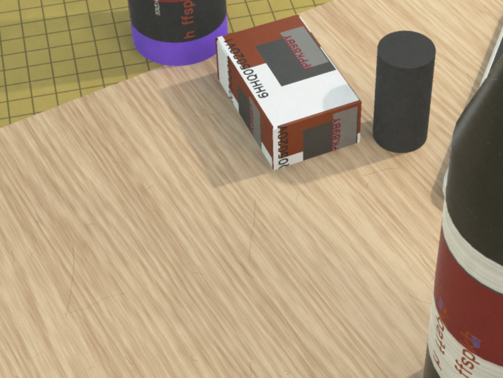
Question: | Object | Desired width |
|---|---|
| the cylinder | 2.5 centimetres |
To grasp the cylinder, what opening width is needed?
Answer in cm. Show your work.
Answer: Depth: about 52.4 cm
Edge pixels: (375, 89), (431, 94)
Size in pixels = sqrt((431 - 375)^2 + (94 - 89)^2) = 56 px
Focal length: about 1190 px
Real size = depth * size in pixels / focal length = 52.4 * 56 / 1190 = 2.5 cm
